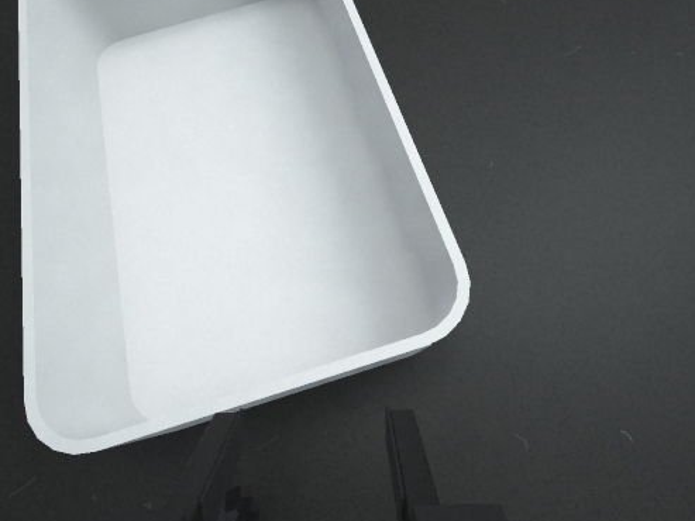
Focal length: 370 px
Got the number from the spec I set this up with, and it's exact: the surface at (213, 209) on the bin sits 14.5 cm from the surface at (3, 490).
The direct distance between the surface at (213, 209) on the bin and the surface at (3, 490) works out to 14.5 cm.
